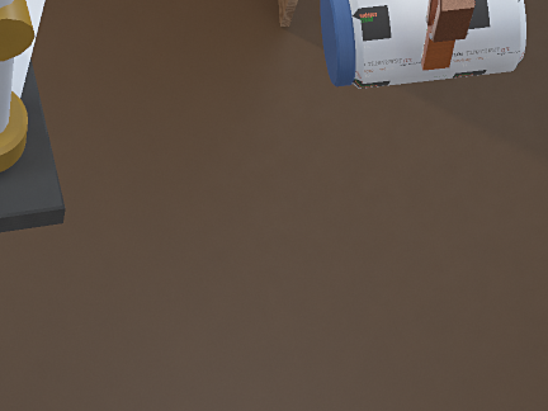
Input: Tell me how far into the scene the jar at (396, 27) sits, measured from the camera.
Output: 126.2 cm
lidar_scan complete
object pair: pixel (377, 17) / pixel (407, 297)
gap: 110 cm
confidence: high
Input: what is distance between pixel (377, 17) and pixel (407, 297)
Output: 110 cm
